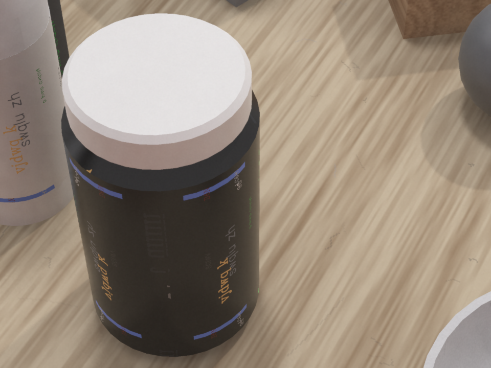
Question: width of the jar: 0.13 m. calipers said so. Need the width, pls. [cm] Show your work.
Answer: Physical size ≈ 13.0 cm (from the question)
So the width is 13.0 cm.
